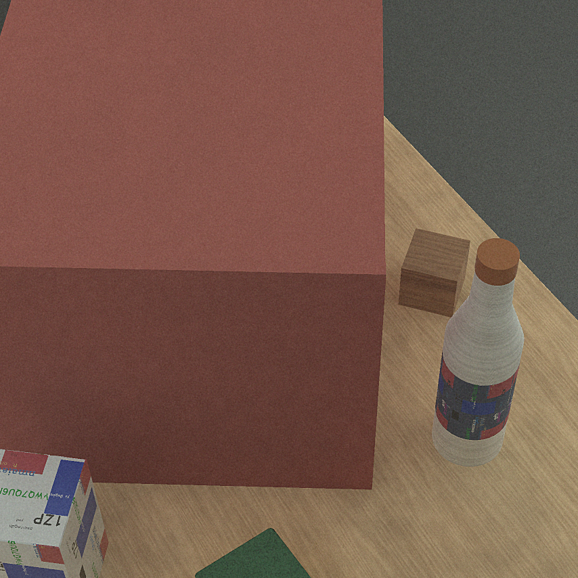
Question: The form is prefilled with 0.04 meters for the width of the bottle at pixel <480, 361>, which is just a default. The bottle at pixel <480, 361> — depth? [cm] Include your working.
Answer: Physical size: about 5.8 cm
Endpoints: (443, 344), (520, 359)
Size in the image = sqrt((520 - 443)^2 + (359 - 344)^2) = 78 px
Focal length: about 1220 px
Distance = focal length * physical size / size in the image = 1220 * 5.8 / 78 = 90.7 cm
